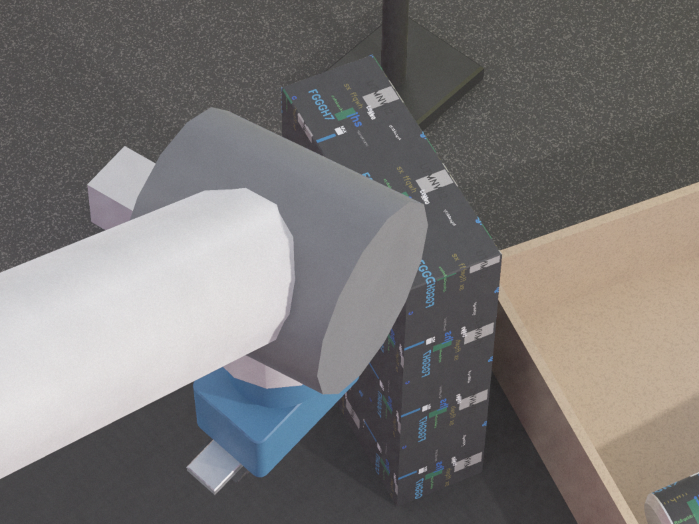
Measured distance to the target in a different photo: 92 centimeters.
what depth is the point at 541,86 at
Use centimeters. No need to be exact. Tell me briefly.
Its depth is about 183 centimeters.
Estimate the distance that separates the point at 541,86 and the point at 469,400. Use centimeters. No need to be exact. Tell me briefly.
They're about 33 centimeters apart.
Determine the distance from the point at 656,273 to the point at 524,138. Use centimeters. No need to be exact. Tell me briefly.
Straight line: 14 centimeters.
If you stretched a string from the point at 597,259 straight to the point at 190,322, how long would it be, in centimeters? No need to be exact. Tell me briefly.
Straight line: 80 centimeters.
